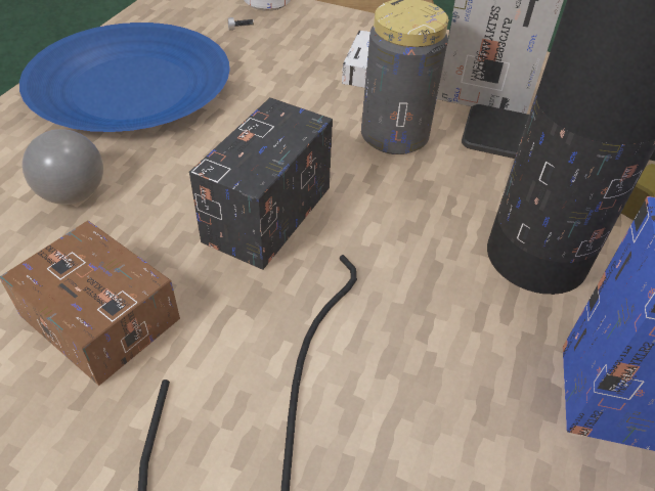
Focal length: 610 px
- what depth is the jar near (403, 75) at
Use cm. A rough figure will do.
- 55 centimeters
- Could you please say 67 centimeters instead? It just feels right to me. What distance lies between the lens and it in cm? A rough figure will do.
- 55 centimeters
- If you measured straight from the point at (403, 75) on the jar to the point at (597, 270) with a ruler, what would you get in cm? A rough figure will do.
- 24 centimeters
